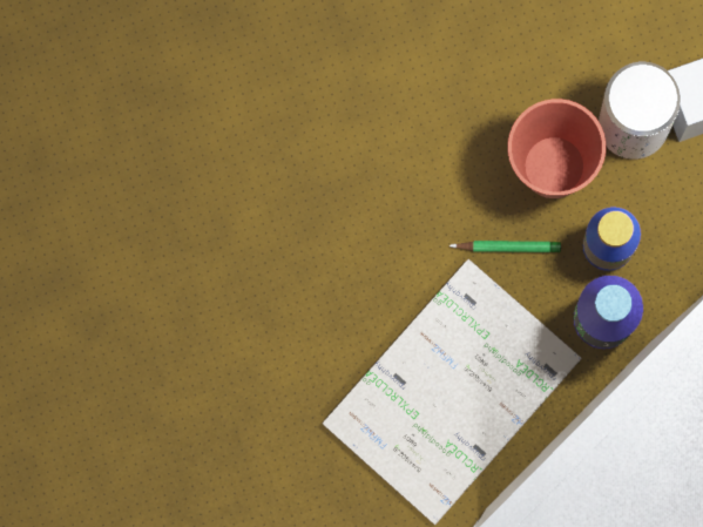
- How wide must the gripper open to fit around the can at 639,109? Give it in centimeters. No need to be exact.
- 6 cm
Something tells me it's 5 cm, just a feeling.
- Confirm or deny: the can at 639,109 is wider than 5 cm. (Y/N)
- Y
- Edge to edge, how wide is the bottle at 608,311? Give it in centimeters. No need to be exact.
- 6 cm
